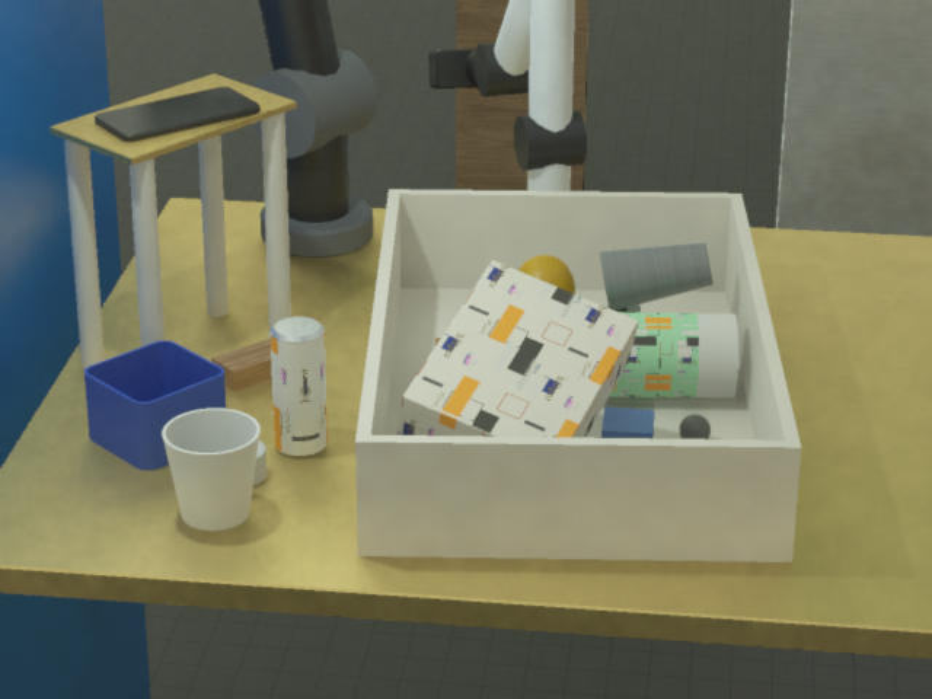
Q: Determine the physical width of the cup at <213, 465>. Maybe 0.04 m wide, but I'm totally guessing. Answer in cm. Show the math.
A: Depth ≈ 210.6 cm
Edge pixels: (171, 468), (254, 468)
Size in pixels = 254 - 171 = 83 px
Focal length ≈ 2260 px
True size = depth × size in pixels / focal length = 210.6 × 83 / 2260 = 7.7 cm
